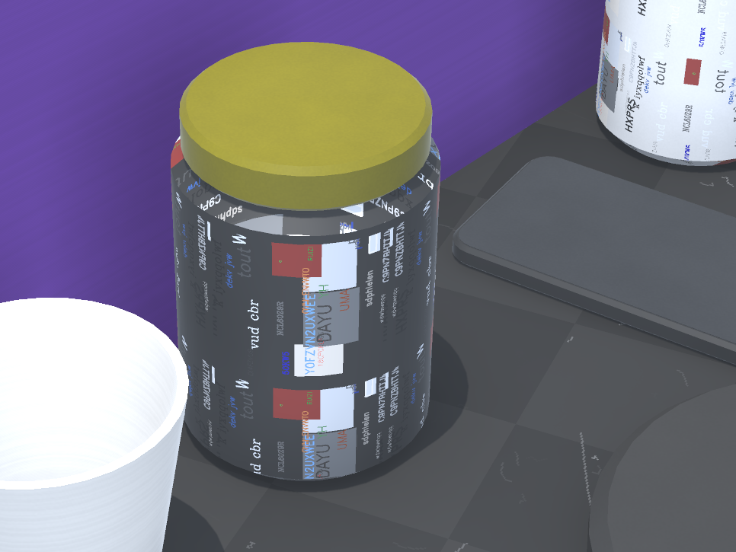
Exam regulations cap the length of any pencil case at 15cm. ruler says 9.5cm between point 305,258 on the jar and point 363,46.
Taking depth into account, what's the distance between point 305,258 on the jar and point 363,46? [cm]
9.5cm

